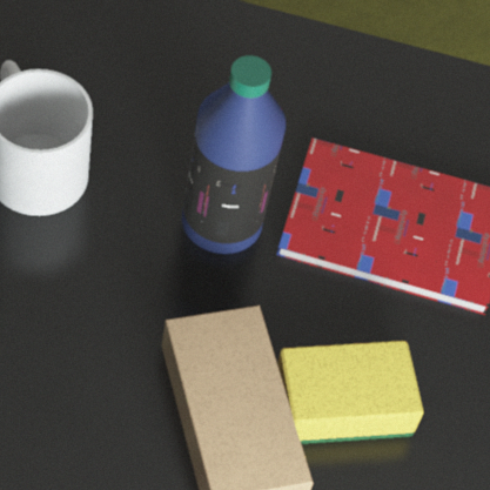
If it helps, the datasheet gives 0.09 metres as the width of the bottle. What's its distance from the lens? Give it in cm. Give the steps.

Actual size ≈ 9.0 cm (from the question)
Opposite edges: (192, 146), (277, 162)
Size in pixels = √((277 − 192)² + (162 − 146)²) = 86 px
Focal length ≈ 1610 px
Depth = focal length × actual size / size in pixels = 1610 × 9.0 / 86 = 168.5 cm
